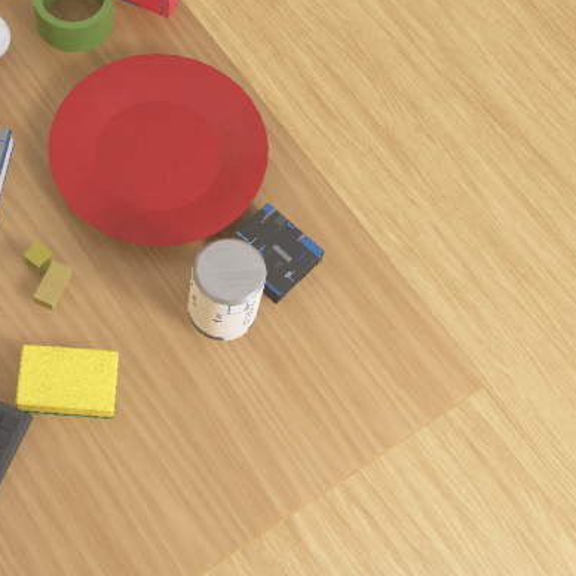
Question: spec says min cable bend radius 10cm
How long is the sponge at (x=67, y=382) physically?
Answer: 10cm

